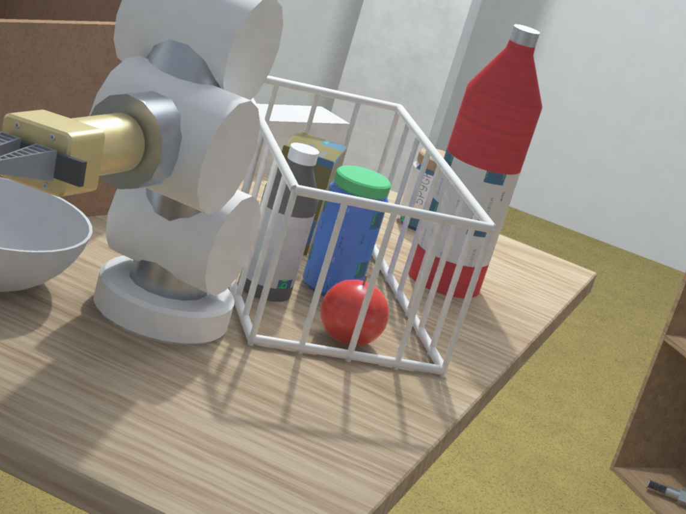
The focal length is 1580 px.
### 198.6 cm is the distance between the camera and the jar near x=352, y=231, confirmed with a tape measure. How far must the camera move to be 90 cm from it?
108.6 cm.

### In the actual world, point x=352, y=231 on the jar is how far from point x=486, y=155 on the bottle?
22.7 cm.

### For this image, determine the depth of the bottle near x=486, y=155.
208.5 cm.

